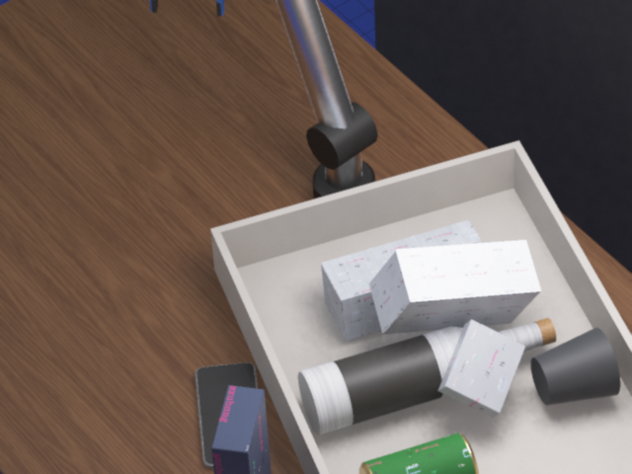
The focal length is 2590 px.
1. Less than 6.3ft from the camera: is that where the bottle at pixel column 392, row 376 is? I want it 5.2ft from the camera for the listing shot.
no
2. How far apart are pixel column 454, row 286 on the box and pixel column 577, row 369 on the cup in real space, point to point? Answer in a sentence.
That's roughly 0.6ft.
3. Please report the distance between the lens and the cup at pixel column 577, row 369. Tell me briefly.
9.6ft.
